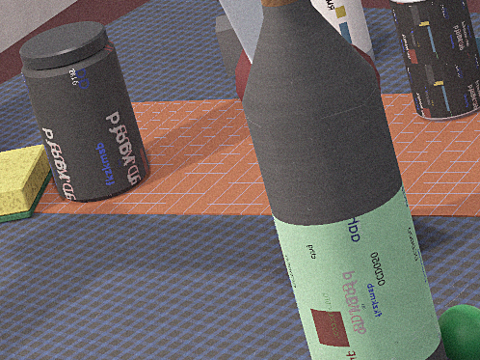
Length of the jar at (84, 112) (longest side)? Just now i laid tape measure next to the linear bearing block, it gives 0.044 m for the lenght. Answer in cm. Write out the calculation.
Distance from the camera ≈ 182.3 cm
Endpoints: (58, 26), (109, 198)
Apparent span = sqrt((109 - 58)^2 + (198 - 26)^2) = 179 px
Focal length ≈ 1980 px
Physical span = distance from the camera * apparent span / focal length = 182.3 * 179 / 1980 = 16.5 cm
